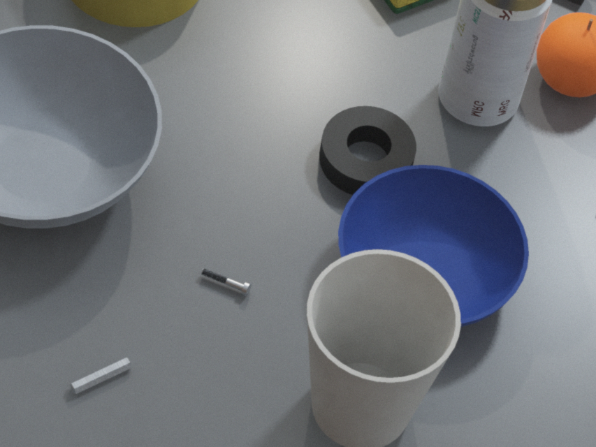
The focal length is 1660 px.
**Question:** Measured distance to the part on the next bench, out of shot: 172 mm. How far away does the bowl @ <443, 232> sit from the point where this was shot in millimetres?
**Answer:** About 1158 mm

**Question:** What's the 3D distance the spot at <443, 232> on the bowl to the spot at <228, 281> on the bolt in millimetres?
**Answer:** About 157 mm

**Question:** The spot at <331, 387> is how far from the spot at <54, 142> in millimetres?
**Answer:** About 302 mm

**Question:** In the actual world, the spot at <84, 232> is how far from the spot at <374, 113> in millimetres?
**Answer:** About 225 mm

